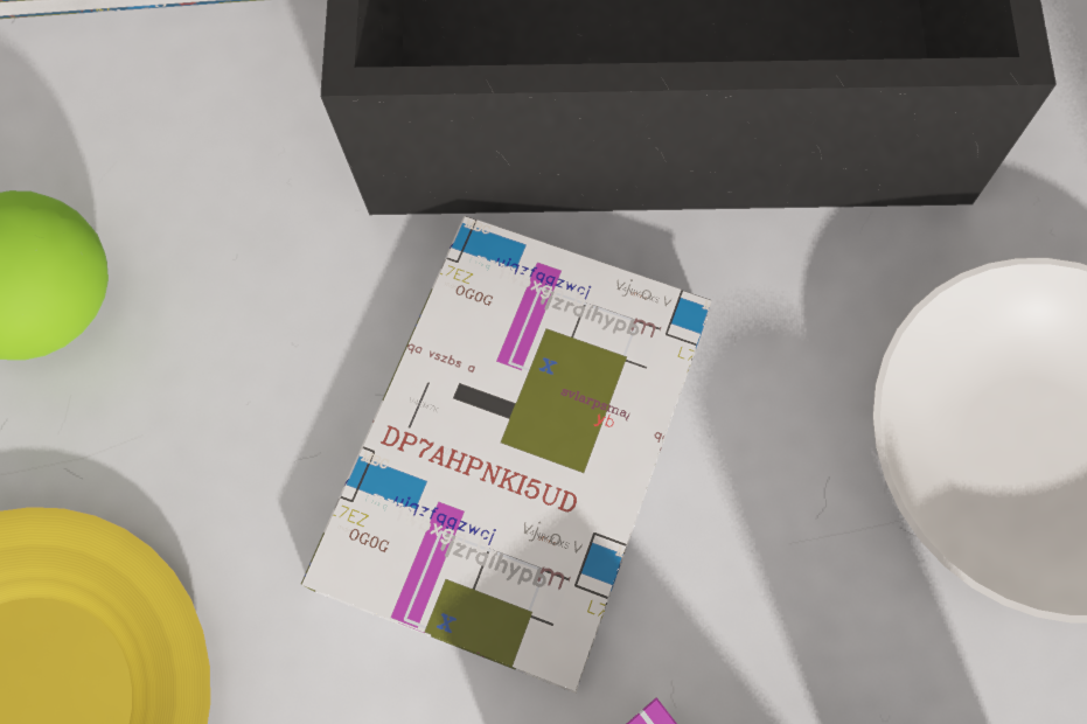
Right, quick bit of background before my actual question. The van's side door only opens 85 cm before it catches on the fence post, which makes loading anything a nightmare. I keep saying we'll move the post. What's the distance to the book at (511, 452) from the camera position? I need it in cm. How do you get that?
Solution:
True size ≈ 18.0 cm
Endpoints: (438, 639), (581, 256)
Size in pixels = √((581 − 438)² + (639 − 256)²) = 409 px
Focal length ≈ 1240 px
Depth = focal length × true size / size in pixels = 1240 × 18.0 / 409 = 54.6 cm
